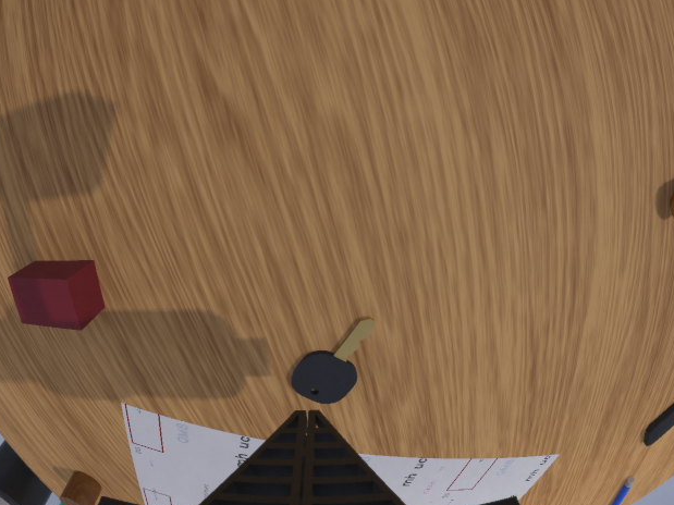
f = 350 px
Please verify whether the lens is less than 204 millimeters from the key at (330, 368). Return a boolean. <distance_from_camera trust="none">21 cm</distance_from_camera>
true
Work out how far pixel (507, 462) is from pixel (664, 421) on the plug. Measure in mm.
Looks like 176 millimeters.
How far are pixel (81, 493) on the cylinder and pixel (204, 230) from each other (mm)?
Straight line: 239 millimeters.
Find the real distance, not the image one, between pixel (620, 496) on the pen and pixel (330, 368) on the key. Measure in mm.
Around 403 millimeters.
